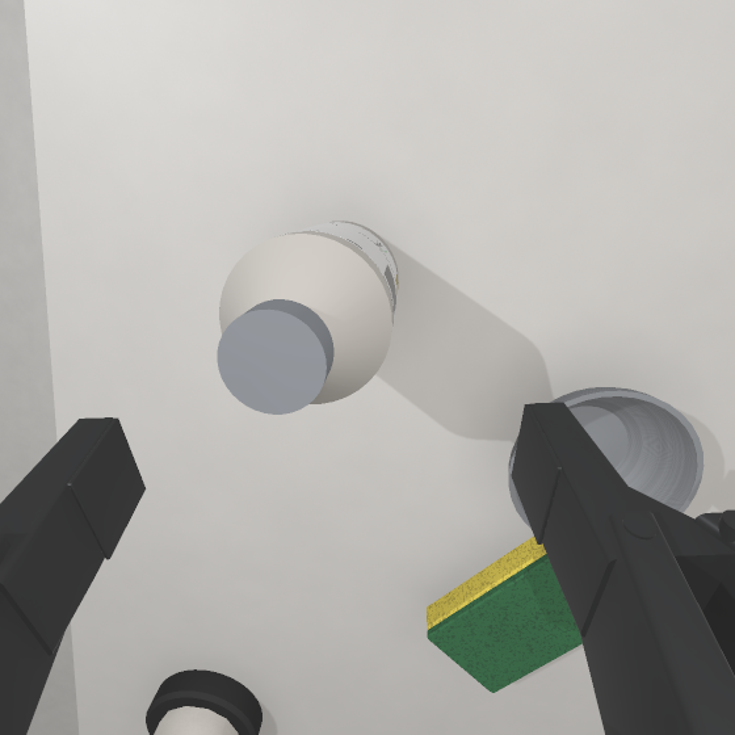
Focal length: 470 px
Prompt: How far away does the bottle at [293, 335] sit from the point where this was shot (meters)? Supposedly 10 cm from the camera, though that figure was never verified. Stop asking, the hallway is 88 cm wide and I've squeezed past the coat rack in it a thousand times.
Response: Approximately 0.122 m.

